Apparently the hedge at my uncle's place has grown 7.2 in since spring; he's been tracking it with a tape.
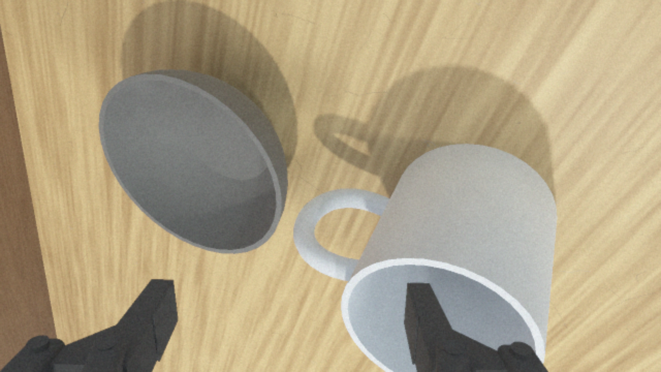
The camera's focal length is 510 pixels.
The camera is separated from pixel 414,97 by 9.4 in.
